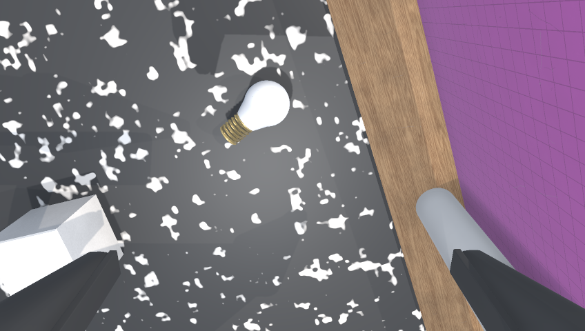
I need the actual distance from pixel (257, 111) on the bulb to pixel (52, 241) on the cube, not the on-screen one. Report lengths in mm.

Measured in 3D, the distance from pixel (257, 111) on the bulb to pixel (52, 241) on the cube is 114 mm.

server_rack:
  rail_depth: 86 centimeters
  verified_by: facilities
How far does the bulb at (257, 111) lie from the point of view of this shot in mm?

In camera coordinates, the bulb at (257, 111) has a depth of 186 mm.

